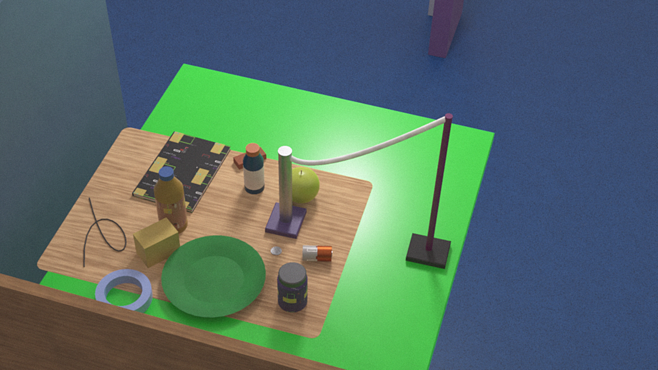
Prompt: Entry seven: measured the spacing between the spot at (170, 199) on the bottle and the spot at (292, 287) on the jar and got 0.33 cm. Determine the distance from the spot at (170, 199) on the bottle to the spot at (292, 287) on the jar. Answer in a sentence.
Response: Roughly 0.33 m. The 0.33 cm figure must have the wrong number or unit.

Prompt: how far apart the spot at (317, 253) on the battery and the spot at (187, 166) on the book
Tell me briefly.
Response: 0.4 m

